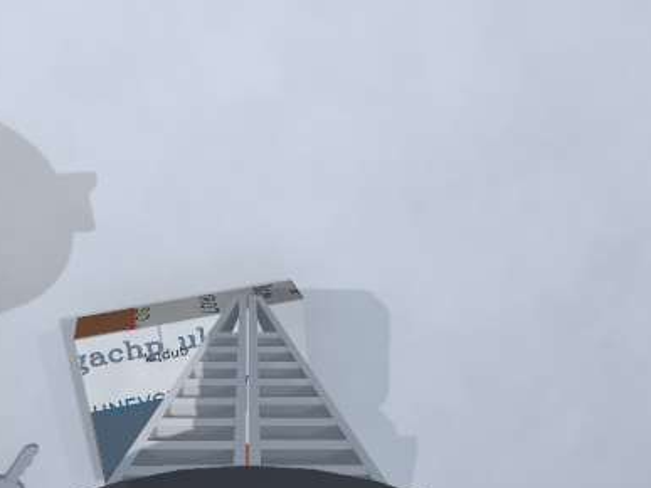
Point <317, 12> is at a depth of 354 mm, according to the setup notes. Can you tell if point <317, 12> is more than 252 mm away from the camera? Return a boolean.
True
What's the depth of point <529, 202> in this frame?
444 mm
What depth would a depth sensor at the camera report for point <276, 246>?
394 mm
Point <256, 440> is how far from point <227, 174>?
252 mm
